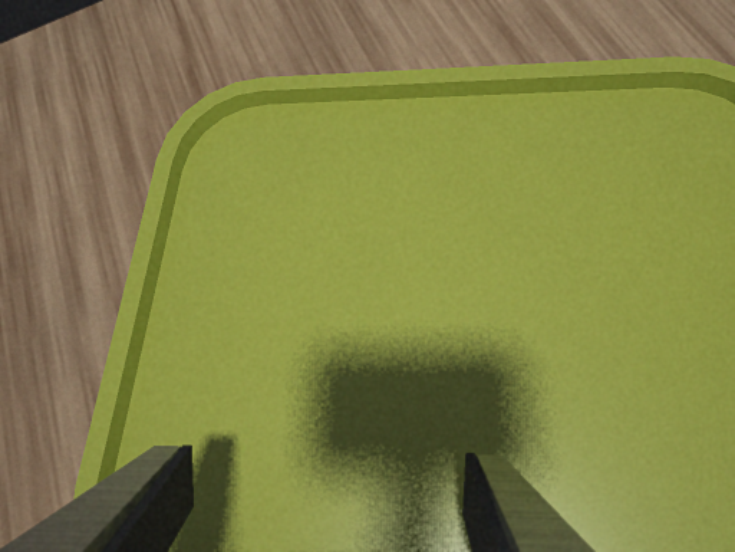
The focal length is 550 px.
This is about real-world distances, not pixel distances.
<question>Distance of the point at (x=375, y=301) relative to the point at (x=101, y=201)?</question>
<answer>~11.3 cm</answer>
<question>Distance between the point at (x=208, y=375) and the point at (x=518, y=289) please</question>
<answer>~9.8 cm</answer>
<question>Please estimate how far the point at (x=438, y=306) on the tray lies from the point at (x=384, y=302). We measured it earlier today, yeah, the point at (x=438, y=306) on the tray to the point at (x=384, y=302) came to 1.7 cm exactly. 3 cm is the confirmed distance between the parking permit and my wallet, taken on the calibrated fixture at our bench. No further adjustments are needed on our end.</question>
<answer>1.7 cm</answer>
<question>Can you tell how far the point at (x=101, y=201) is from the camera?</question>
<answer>~20.7 cm</answer>
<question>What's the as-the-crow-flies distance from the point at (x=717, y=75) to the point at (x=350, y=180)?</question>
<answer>~12.4 cm</answer>
